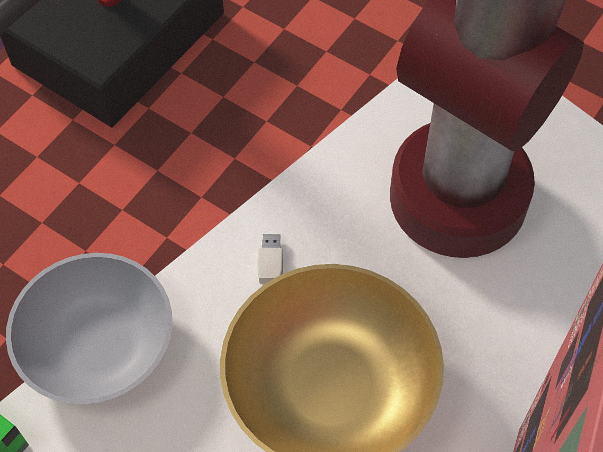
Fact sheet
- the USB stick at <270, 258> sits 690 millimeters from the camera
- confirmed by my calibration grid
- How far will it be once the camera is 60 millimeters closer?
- 630 millimeters
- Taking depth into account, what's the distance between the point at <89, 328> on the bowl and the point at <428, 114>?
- 278 millimeters
